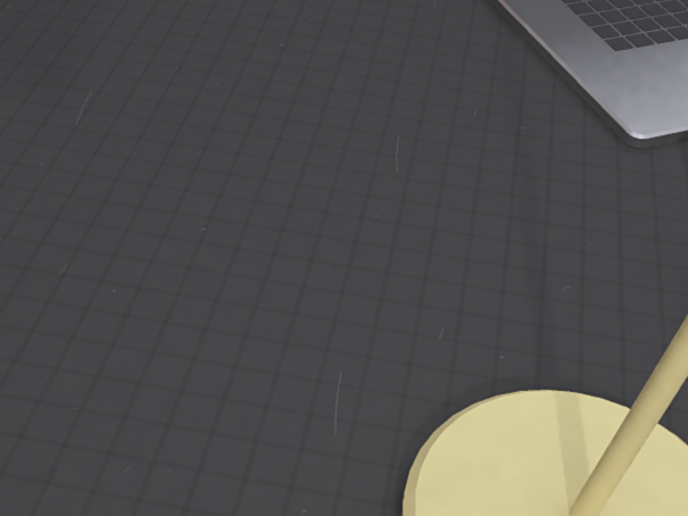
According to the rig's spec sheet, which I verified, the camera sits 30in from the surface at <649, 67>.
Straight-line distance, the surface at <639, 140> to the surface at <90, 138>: 14.5in.
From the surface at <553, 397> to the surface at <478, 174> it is 8in.
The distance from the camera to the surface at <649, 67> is 30in.
